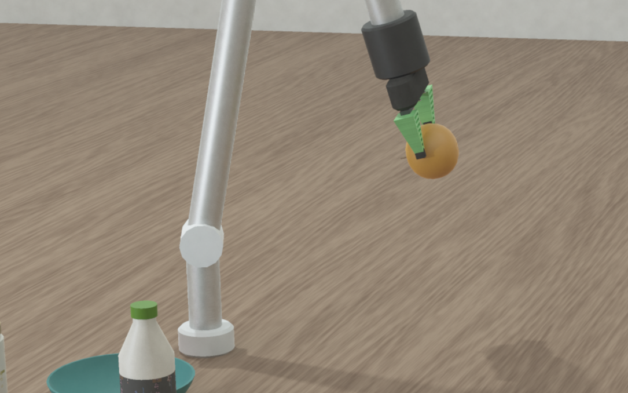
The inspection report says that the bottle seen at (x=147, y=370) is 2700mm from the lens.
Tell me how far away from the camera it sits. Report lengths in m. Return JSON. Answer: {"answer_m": 2.7}
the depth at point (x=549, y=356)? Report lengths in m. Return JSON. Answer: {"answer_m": 3.22}
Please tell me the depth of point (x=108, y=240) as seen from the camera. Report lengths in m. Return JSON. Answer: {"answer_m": 4.09}
